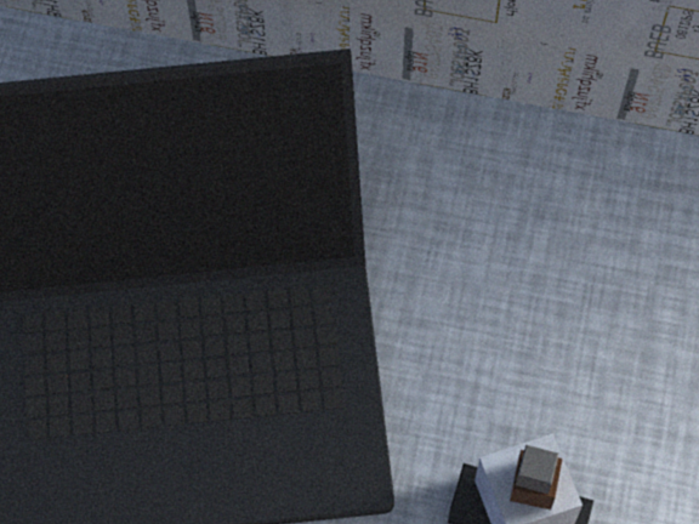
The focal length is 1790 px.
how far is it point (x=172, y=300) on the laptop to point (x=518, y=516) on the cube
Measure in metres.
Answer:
0.36
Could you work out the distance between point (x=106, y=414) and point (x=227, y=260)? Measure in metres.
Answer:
0.17
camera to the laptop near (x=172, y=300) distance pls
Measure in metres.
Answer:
1.52
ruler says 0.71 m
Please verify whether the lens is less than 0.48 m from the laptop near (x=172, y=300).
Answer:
no
